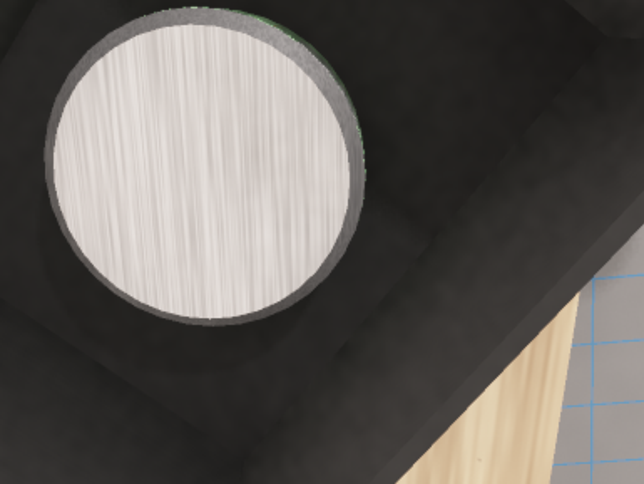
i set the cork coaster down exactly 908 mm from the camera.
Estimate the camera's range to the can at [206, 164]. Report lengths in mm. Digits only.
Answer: 183
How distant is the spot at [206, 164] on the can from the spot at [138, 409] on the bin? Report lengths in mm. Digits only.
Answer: 95
